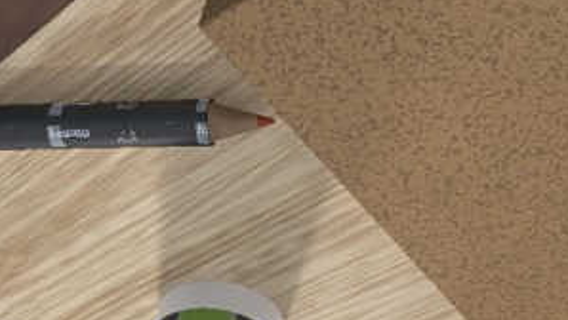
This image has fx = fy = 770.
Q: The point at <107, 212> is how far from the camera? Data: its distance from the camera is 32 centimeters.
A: 32 centimeters.
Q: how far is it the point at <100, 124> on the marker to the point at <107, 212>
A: 6.4 centimeters.
